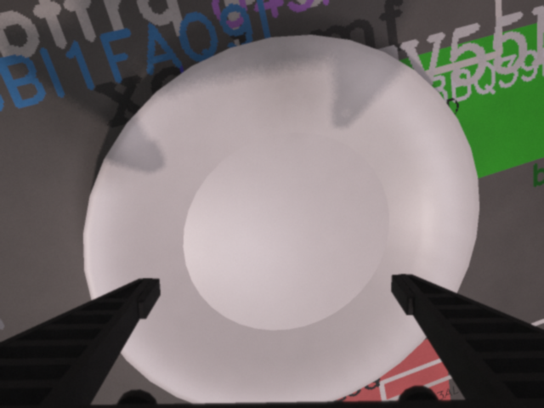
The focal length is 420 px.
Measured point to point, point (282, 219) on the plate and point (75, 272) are 9 centimeters apart.
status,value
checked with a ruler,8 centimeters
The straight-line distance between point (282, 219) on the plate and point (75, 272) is 8 centimeters.
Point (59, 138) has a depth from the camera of 14 centimeters.
